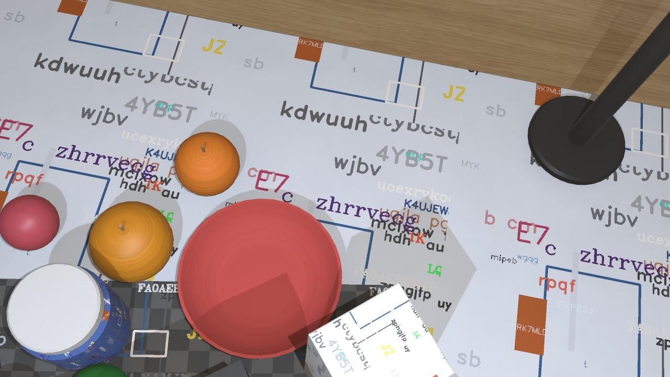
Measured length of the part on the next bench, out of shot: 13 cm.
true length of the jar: 11.2 cm
